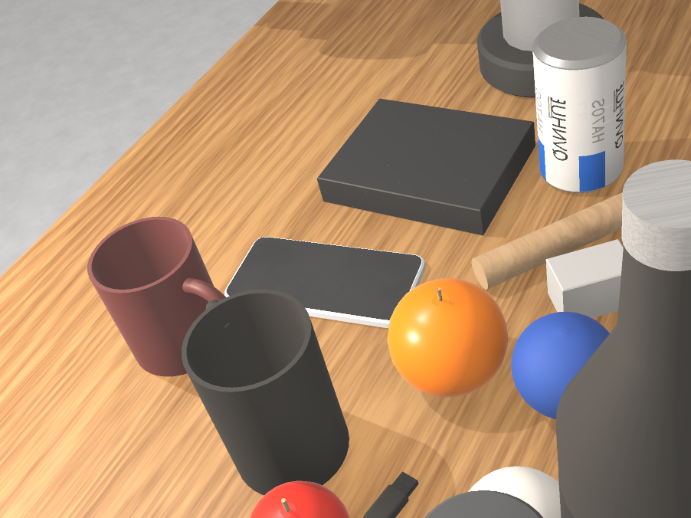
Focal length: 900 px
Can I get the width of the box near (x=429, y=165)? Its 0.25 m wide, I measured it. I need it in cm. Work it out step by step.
Physical size ≈ 25.0 cm (as stated)
No estimate is needed, so the answer is 25.0 cm.
